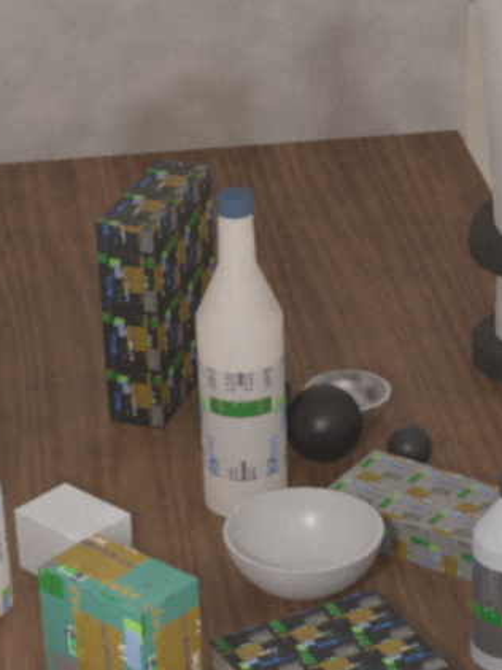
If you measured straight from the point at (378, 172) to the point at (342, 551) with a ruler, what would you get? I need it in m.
0.87 m.
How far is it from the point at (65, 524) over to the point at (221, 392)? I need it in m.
0.18 m.
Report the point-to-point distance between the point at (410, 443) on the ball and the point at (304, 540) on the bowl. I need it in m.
0.16 m.
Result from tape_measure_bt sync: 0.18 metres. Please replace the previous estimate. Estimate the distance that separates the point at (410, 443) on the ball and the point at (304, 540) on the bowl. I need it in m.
0.18 m.
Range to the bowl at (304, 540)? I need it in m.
2.14 m.
